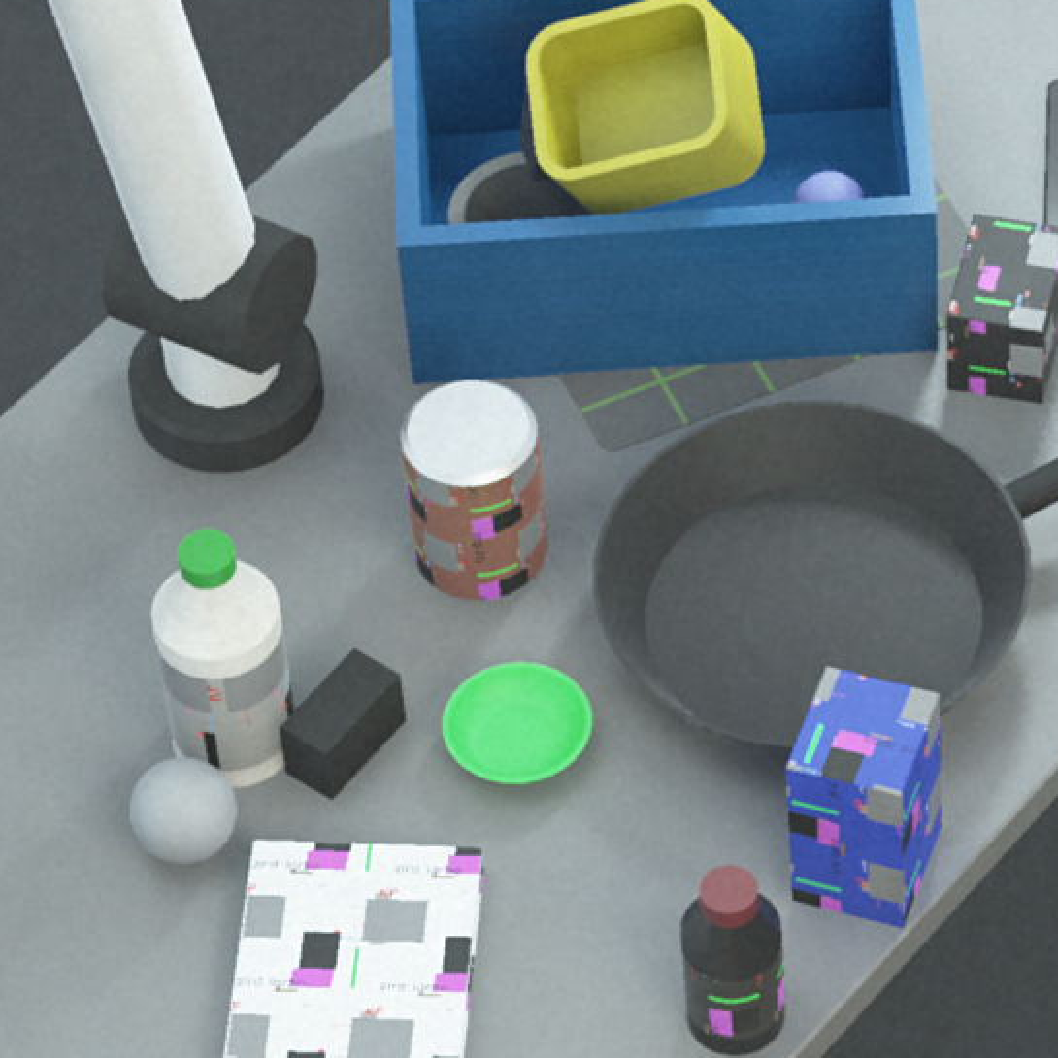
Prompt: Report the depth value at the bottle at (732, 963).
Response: 3.18 meters

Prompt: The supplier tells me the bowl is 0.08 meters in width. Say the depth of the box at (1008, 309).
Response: 3.52 meters

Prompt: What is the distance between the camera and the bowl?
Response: 3.42 meters

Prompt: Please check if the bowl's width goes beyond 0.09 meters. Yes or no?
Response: no

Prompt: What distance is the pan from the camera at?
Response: 3.49 meters

